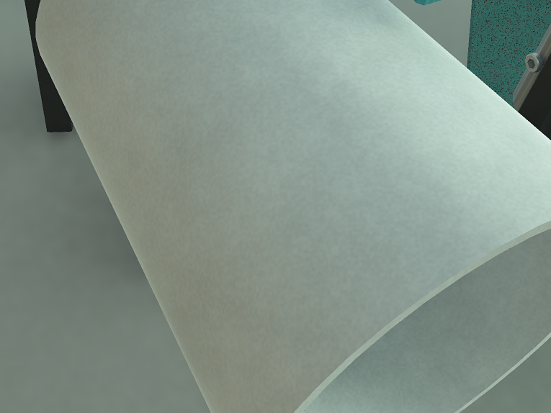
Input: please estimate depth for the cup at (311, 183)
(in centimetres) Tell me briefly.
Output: The cup at (311, 183) has a depth from the camera of 19.8 cm.
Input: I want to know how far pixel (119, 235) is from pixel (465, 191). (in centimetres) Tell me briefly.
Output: In the real scene, pixel (119, 235) and pixel (465, 191) are separated by 180 cm, point to point.
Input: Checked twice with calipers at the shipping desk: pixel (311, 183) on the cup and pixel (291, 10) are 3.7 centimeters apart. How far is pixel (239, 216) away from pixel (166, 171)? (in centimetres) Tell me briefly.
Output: A string stretched from pixel (239, 216) to pixel (166, 171) would measure 2 cm.
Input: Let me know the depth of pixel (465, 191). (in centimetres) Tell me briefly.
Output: Measured from the camera, pixel (465, 191) is 19.1 cm away.
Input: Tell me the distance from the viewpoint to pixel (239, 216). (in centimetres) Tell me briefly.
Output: Relative to the camera, pixel (239, 216) sits at a depth of 20.1 cm.
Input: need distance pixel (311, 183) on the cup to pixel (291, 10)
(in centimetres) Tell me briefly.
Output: Measured in 3D, the distance from pixel (311, 183) on the cup to pixel (291, 10) is 3.7 cm.
